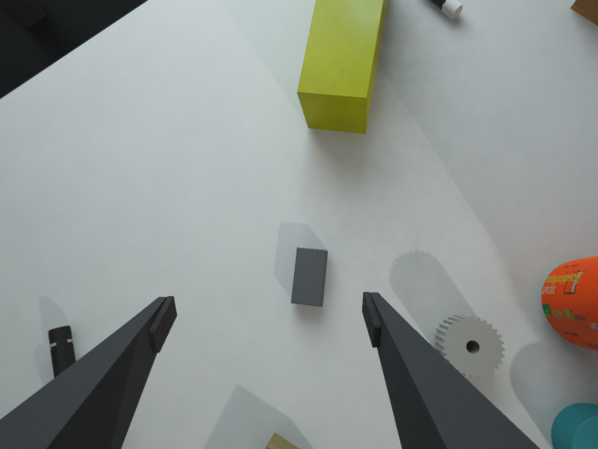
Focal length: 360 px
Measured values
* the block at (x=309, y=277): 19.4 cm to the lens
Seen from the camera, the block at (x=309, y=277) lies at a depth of 19.4 cm.
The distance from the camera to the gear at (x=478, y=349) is 16.5 cm.
